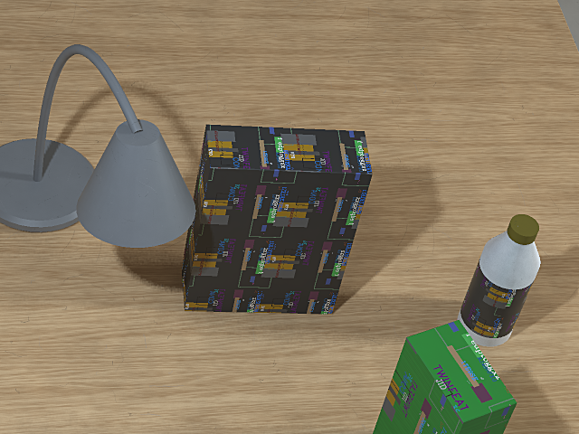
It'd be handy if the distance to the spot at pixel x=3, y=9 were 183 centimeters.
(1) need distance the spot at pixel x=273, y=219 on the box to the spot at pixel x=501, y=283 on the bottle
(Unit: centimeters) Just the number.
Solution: 25
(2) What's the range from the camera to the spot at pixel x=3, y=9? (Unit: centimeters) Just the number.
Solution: 193
